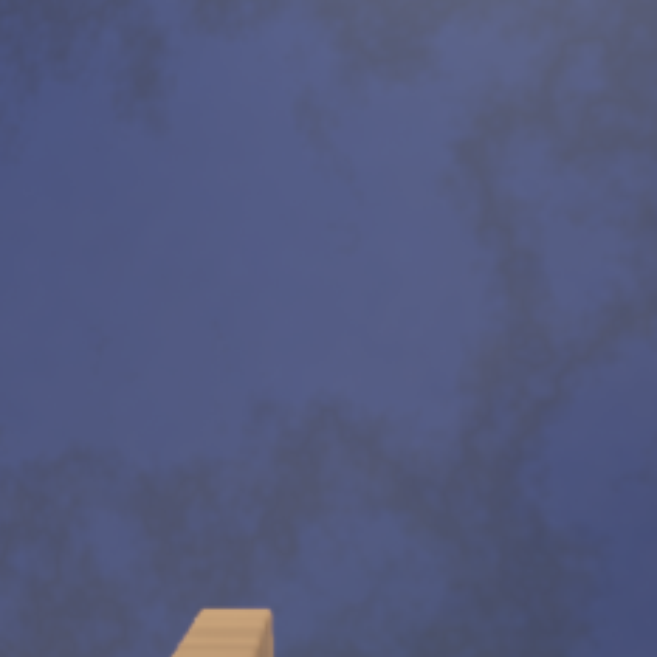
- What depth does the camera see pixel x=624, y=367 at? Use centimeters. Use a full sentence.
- Pixel x=624, y=367 is at a depth of 15.4 cm.
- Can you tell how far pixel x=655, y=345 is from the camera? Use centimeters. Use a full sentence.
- Pixel x=655, y=345 is at a depth of 15.2 cm.
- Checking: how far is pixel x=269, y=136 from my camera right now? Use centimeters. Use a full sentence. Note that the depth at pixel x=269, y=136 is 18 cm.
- Pixel x=269, y=136 has a depth from the camera of 18 cm.
